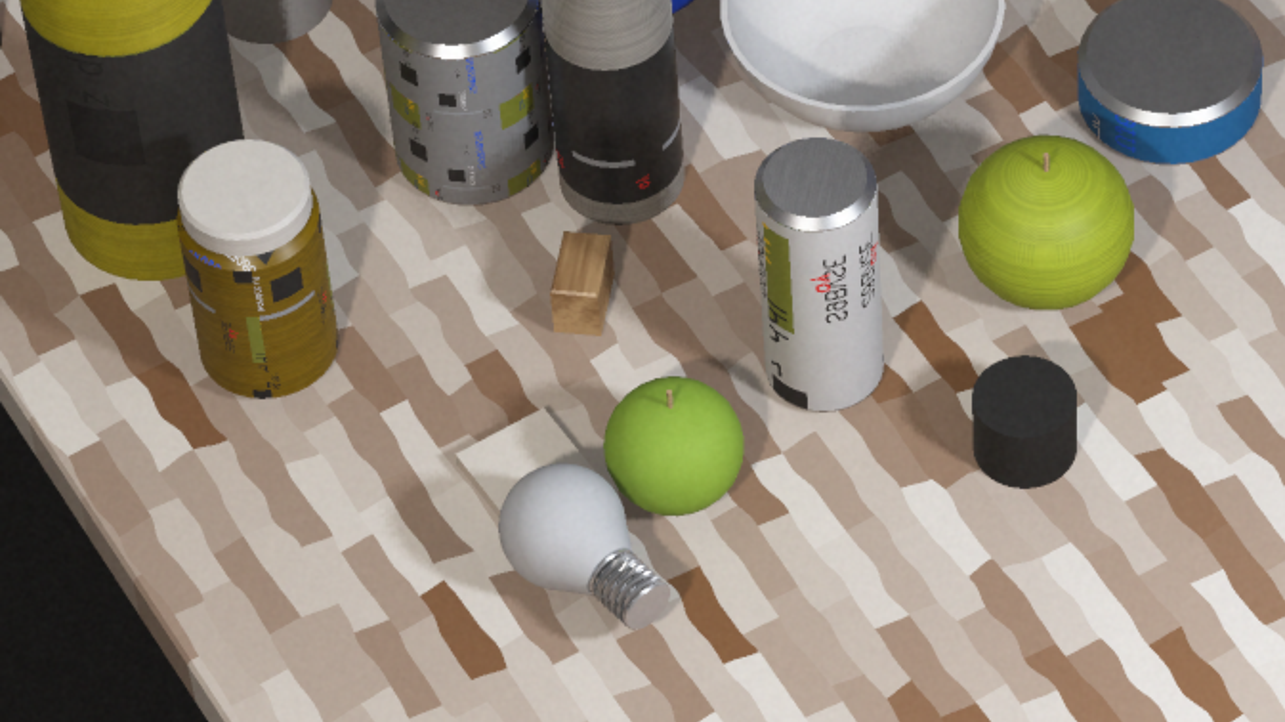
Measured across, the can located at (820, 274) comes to 5 centimeters.
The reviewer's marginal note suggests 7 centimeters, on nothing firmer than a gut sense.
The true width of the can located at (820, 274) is 5 centimeters.
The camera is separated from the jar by 263 centimeters.
